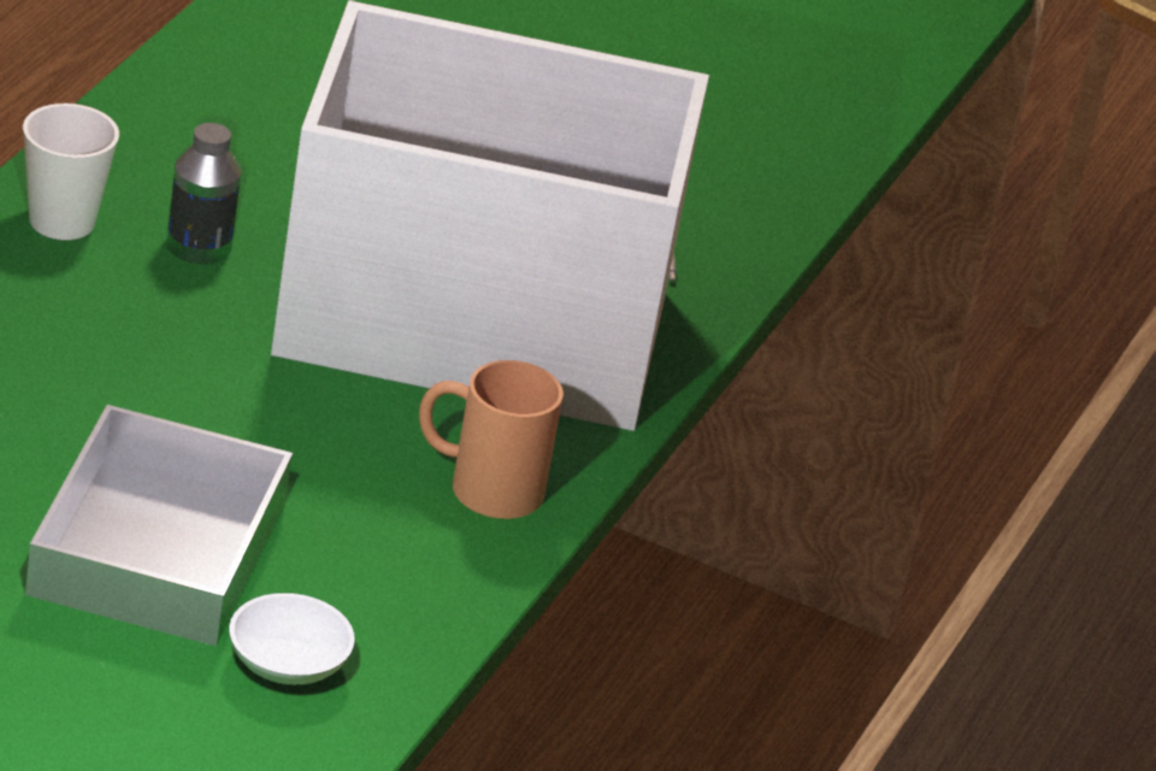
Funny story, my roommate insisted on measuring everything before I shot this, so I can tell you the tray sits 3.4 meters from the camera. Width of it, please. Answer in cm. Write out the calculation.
Distance from the camera ~ 340.0 cm (from the question)
Edges: (56, 497), (260, 551)
Size in pixels = sqrt((260 - 56)**2 + (551 - 497)**2) = 211 px
Focal length ~ 4520 px
Physical size = distance from the camera * size in pixels / focal length = 340.0 * 211 / 4520 = 15.9 cm
